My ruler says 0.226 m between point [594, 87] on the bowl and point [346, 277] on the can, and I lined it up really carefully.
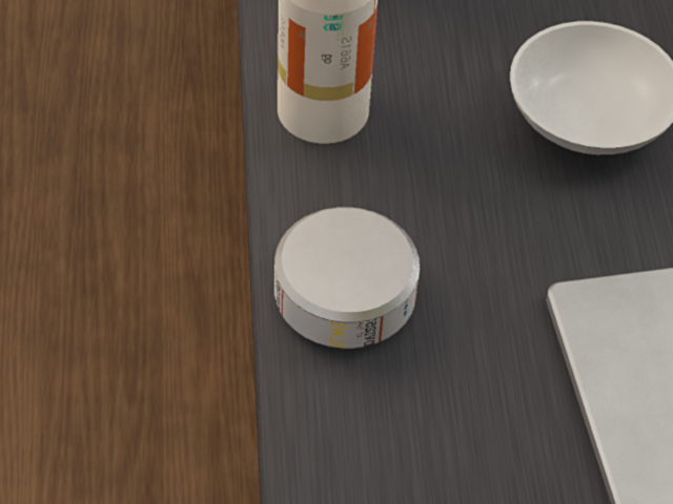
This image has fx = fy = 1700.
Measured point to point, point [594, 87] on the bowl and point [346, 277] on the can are 0.226 m apart.
